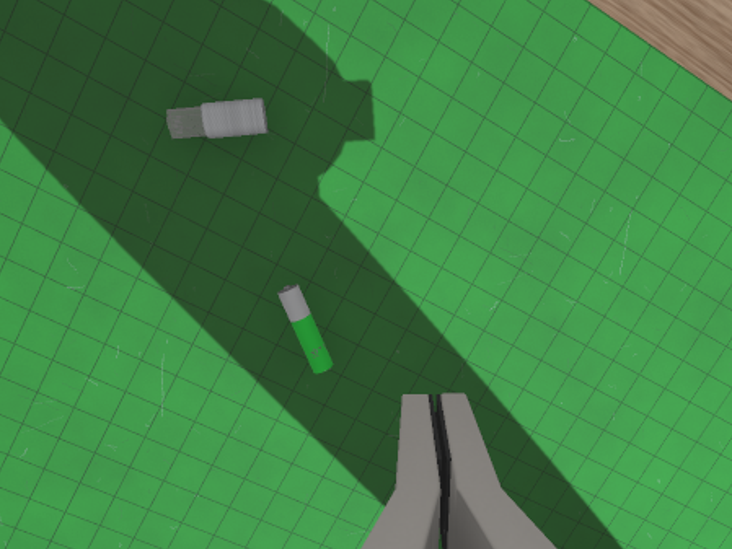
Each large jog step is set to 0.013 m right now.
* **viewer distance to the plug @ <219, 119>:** 0.22 m.
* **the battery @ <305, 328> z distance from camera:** 0.243 m.
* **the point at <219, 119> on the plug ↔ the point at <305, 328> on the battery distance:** 0.101 m.
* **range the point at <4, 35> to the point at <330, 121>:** 0.141 m.
